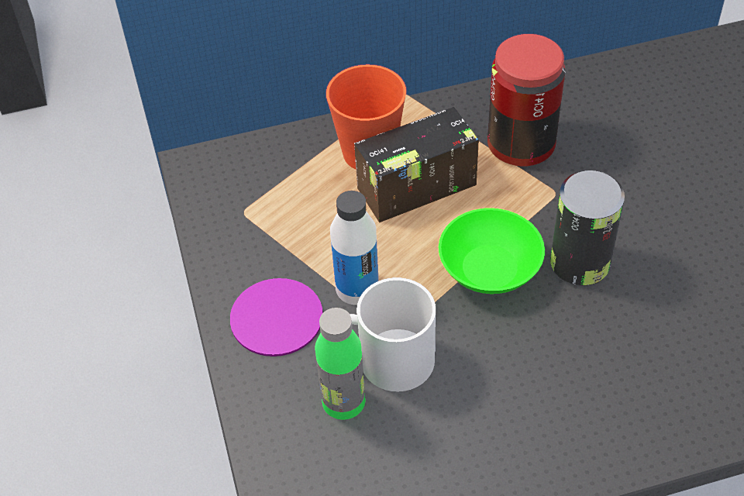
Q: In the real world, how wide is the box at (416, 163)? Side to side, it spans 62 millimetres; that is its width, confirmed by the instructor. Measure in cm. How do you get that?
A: True size = 6.2 cm (your figure)
So the width is 6.2 cm.
